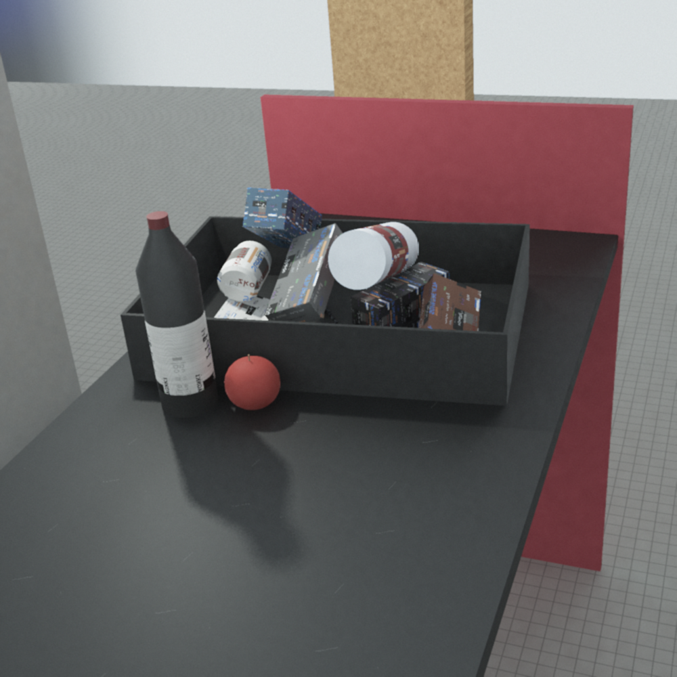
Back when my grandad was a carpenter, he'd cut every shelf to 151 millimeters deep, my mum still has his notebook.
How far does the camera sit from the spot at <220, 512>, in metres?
1.3
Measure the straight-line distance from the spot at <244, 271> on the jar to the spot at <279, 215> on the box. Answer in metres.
0.11
